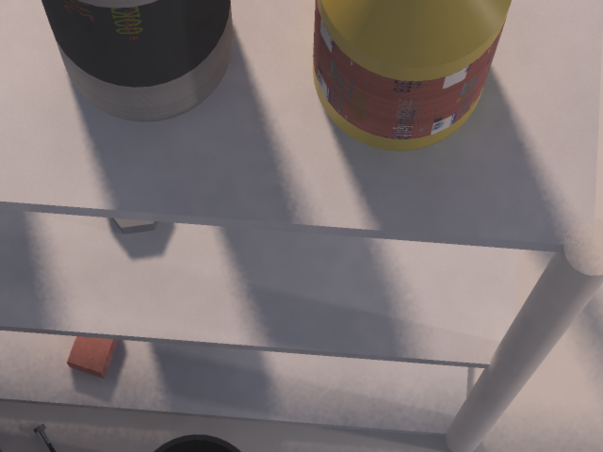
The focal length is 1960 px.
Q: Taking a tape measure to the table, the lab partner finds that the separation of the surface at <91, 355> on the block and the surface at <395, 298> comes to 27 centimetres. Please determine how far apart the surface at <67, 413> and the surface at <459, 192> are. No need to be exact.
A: Approximately 52 centimetres.
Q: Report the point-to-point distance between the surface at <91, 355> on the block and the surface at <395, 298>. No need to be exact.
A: 27 centimetres.
